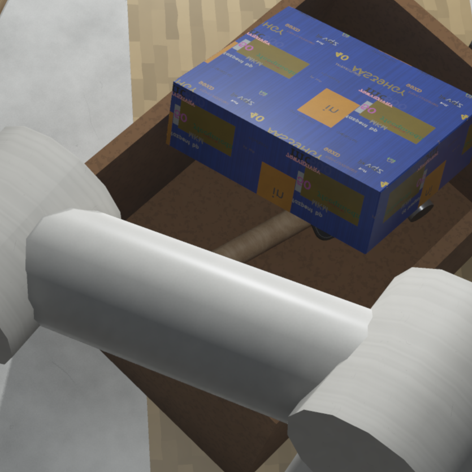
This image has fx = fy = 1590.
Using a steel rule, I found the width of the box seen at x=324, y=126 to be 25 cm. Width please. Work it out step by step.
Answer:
Physical size = 25.0 cm (your figure)
So the width is 25.0 cm.
